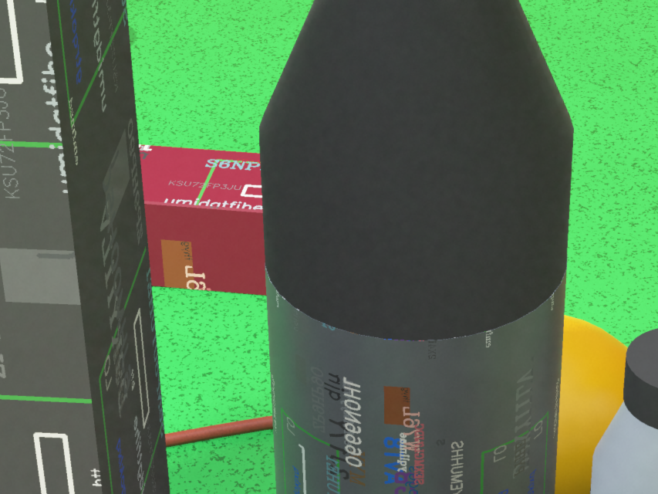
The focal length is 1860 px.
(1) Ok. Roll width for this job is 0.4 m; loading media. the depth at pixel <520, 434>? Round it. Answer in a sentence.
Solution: In camera coordinates, pixel <520, 434> has a depth of 0.46 m.
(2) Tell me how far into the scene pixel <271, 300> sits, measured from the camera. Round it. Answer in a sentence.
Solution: Measured from the camera, pixel <271, 300> is 0.46 m away.
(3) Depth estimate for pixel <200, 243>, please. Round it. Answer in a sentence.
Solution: Relative to the camera, pixel <200, 243> sits at a depth of 0.72 m.
